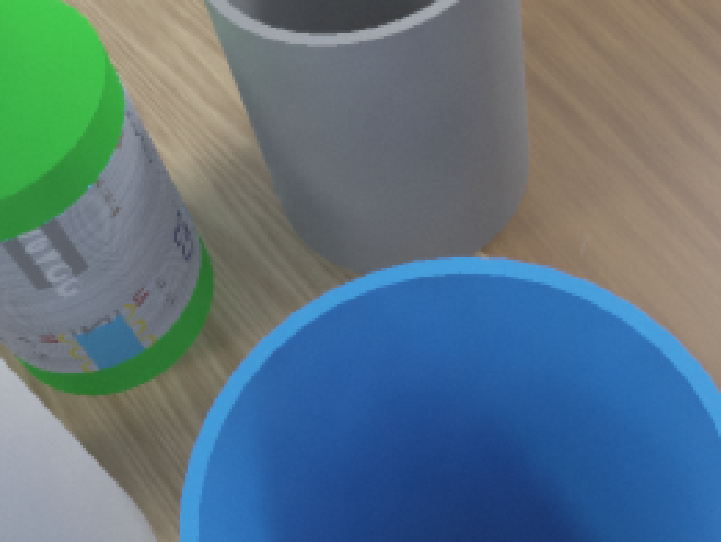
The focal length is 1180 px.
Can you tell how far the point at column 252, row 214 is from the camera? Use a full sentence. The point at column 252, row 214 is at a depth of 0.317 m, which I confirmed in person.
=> Measured from the camera, the point at column 252, row 214 is 0.317 m away.
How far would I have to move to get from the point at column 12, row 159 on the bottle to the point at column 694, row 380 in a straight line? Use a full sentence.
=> The straight-line distance between the point at column 12, row 159 on the bottle and the point at column 694, row 380 is 0.13 m.
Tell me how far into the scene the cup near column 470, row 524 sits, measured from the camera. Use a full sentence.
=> Measured from the camera, the cup near column 470, row 524 is 0.246 m away.
